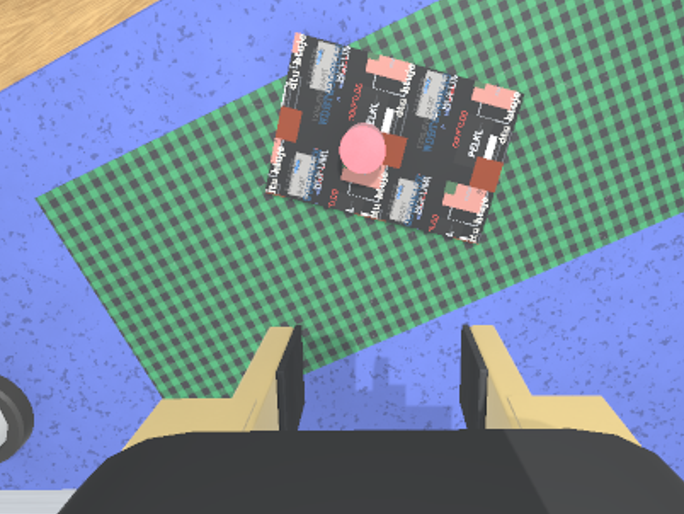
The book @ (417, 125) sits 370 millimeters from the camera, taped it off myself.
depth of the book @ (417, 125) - 370 millimeters
